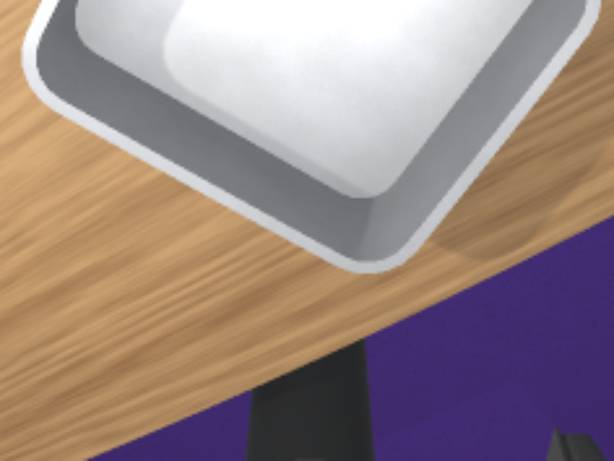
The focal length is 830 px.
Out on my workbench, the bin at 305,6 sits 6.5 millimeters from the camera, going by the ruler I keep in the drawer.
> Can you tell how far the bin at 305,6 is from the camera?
That 6.5 millimeters doesn't fit this picture. I'd estimate 375 millimeters.
